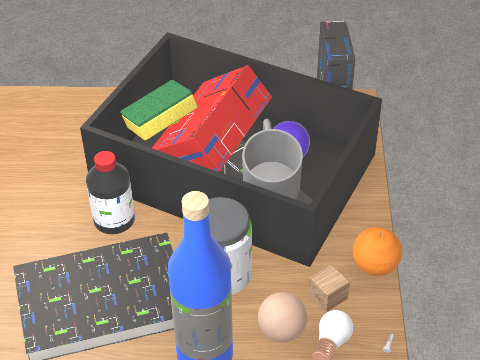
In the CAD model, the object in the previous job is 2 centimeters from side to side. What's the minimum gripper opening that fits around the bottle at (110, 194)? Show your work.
Distance from the camera ≈ 136.5 cm
Endpoints: (89, 195), (131, 188)
Apparent span = √((131 − 89)² + (195 − 188)²) = 43 px
Focal length ≈ 940 px
True span = distance from the camera × apparent span / focal length = 136.5 × 43 / 940 = 6.2 cm
